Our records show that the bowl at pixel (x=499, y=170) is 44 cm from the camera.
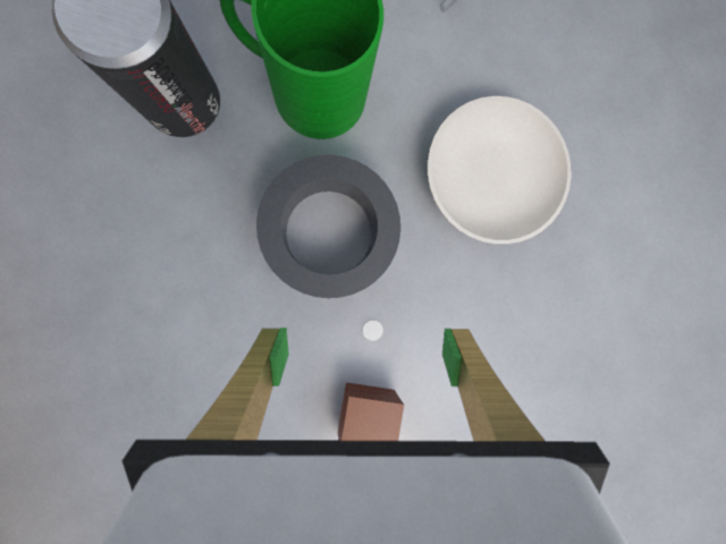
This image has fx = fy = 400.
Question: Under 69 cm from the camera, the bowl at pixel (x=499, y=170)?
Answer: Yes.

